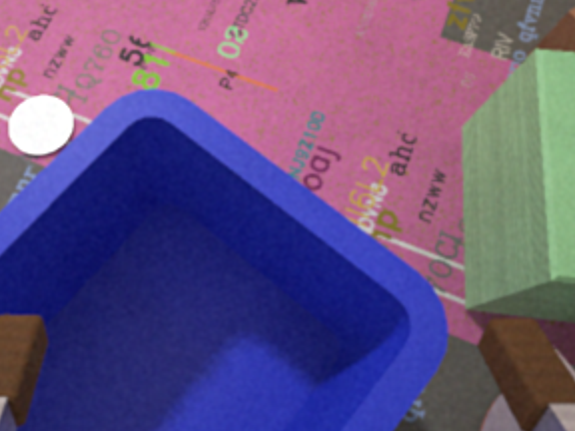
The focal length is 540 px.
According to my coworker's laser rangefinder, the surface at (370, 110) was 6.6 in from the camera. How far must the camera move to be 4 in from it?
2.6 in

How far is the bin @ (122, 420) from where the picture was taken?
Approximately 5 in

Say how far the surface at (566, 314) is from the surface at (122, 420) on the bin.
Approximately 4.3 in

